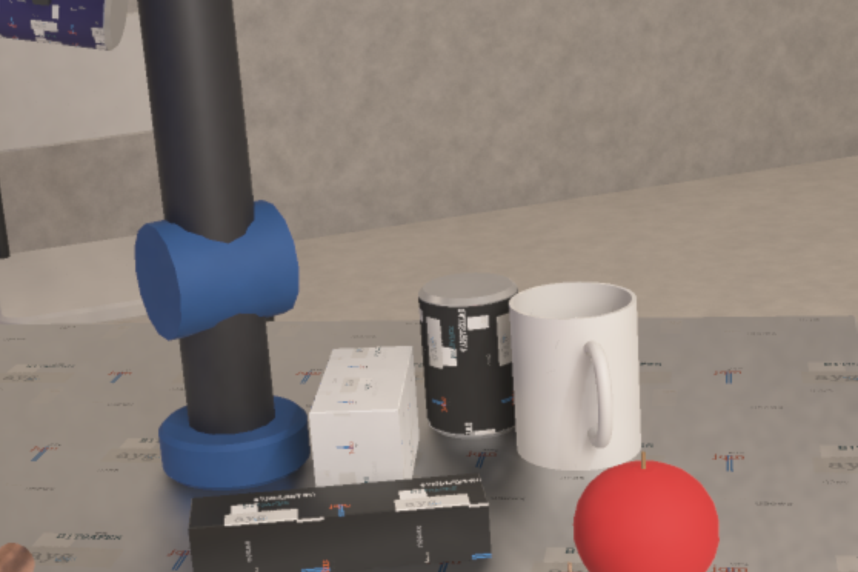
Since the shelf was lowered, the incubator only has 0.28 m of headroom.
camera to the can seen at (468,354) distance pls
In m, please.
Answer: 1.172
